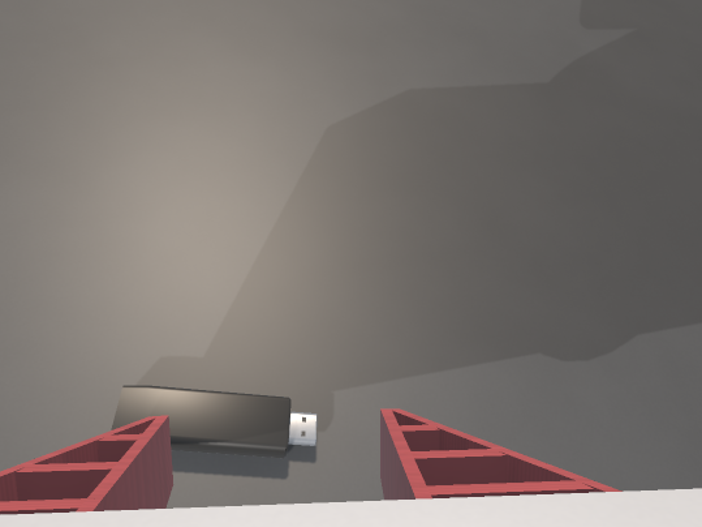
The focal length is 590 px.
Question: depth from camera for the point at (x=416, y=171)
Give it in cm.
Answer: 22.1

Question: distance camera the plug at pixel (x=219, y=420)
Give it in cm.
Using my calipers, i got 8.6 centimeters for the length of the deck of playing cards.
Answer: 14.1

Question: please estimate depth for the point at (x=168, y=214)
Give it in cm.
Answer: 18.6

